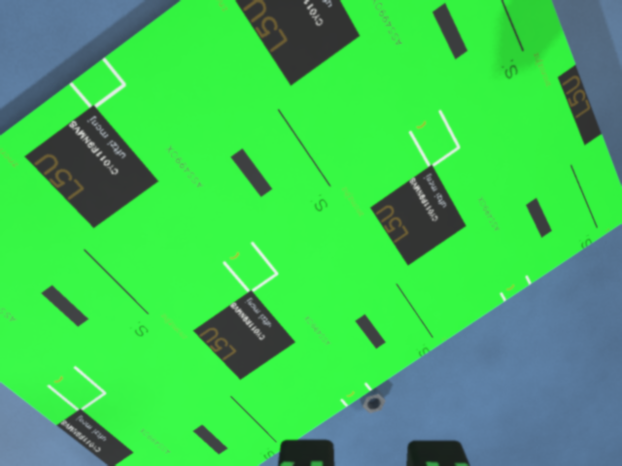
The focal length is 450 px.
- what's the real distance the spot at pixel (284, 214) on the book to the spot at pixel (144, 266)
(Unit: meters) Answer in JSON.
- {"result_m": 0.051}
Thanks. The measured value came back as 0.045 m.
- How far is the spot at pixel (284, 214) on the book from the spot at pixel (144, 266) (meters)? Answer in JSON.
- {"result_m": 0.045}
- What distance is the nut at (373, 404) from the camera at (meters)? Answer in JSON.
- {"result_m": 0.186}
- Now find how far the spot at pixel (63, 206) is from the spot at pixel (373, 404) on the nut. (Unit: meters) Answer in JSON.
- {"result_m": 0.138}
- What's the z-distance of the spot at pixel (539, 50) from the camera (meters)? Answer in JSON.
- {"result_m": 0.134}
